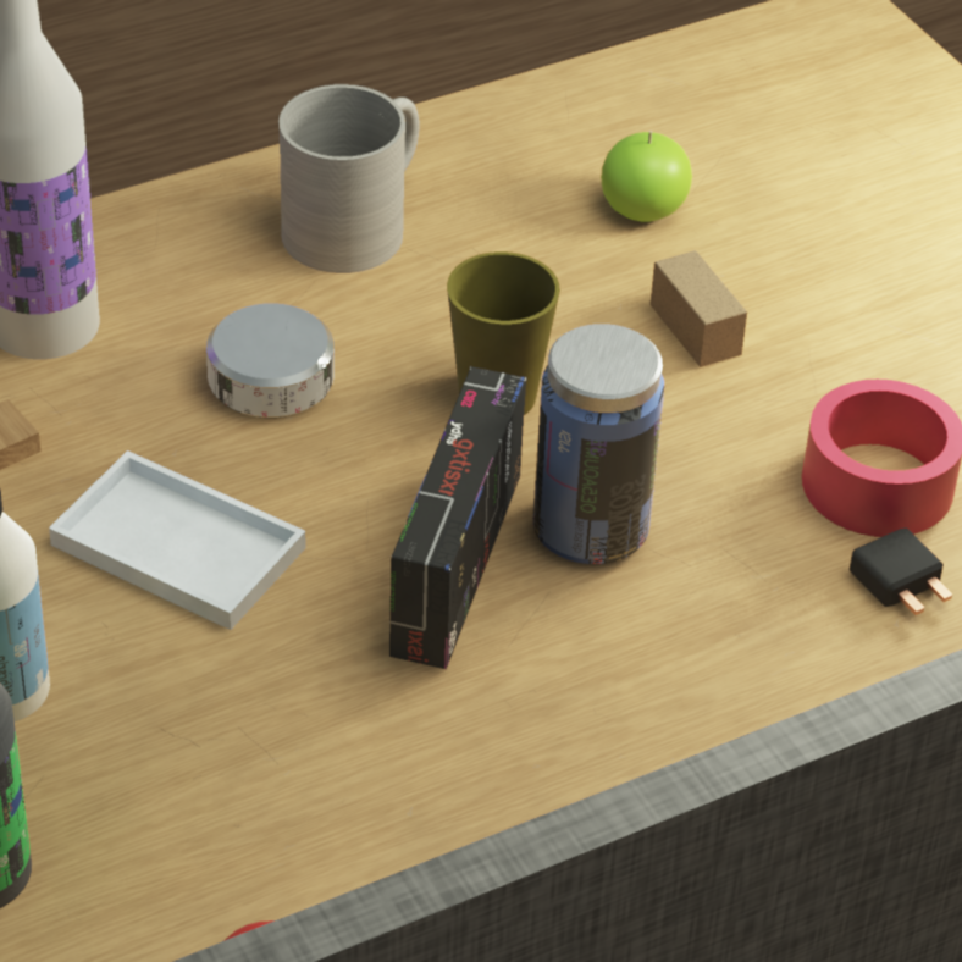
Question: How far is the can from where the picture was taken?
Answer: 1.82m

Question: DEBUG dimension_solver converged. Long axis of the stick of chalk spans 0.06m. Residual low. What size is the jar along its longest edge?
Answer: 0.15m

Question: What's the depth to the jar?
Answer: 1.65m

